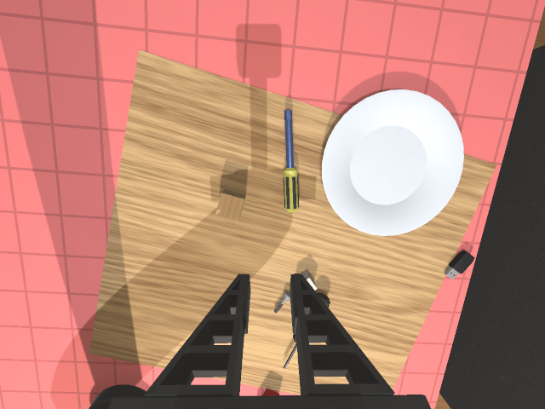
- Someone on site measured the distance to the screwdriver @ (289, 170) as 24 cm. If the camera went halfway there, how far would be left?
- Going by the figure you gave, it's 12 cm.
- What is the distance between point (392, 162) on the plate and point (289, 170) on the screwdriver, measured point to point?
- I get 11 cm.
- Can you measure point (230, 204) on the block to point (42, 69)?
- 21.4 cm
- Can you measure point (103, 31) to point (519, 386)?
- 83.1 cm
